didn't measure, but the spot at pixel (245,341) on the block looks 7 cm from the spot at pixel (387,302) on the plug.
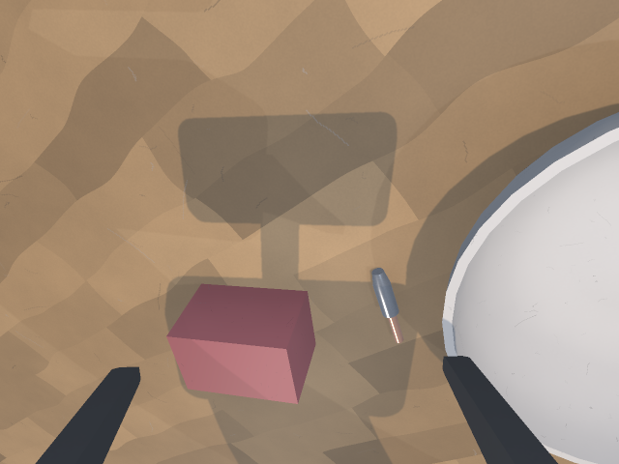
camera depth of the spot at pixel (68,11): 16.3 cm.
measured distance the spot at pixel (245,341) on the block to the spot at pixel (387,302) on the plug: 6.2 cm.
